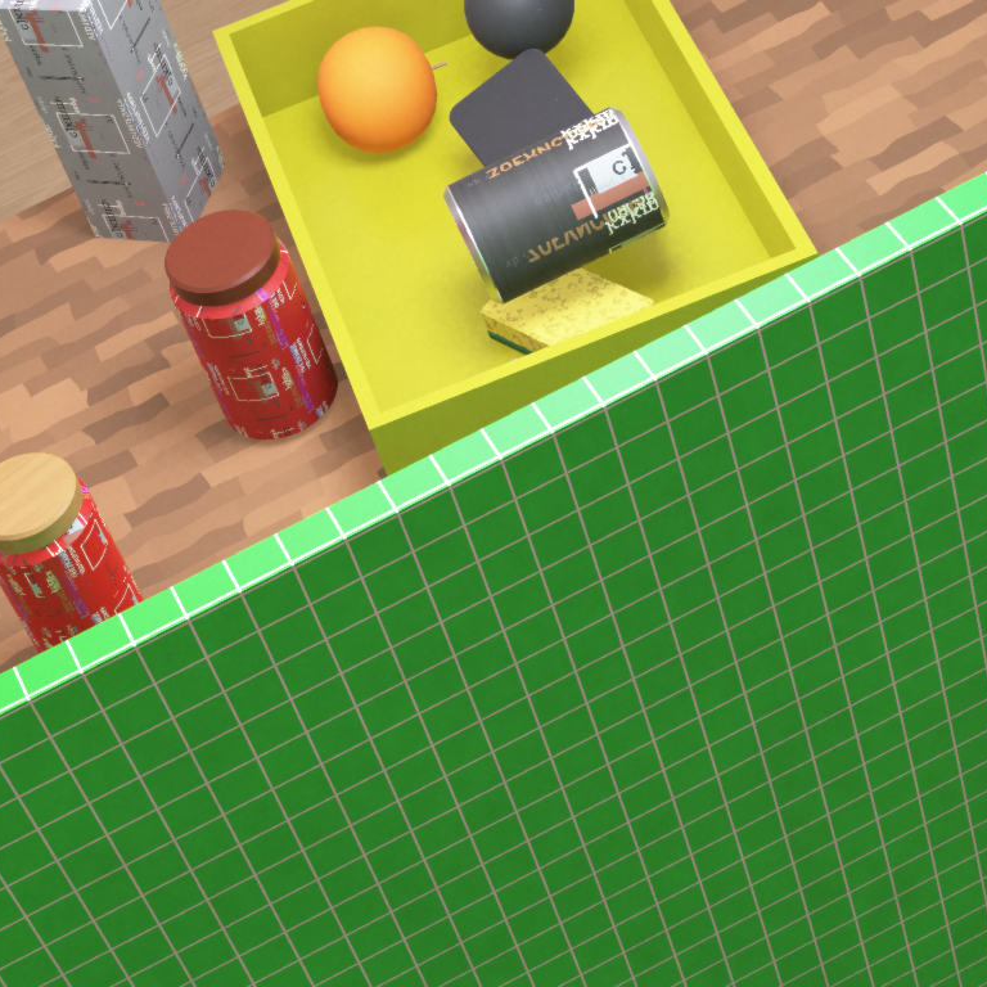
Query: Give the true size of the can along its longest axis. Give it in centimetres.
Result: 11 cm.
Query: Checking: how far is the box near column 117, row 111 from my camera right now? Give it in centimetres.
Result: 178 cm.
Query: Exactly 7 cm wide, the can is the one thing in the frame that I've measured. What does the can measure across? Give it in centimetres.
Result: 7 cm.
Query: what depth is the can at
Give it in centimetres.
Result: 158 cm.
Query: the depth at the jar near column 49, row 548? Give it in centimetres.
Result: 150 cm.
